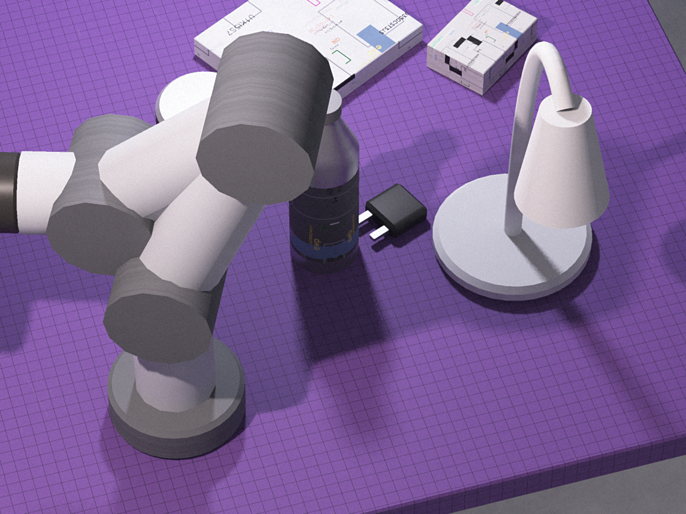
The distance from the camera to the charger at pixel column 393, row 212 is 2.48 m.
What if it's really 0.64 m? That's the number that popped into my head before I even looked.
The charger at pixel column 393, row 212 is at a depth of 2.48 m.
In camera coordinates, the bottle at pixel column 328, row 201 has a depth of 2.38 m.
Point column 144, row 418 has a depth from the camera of 2.31 m.
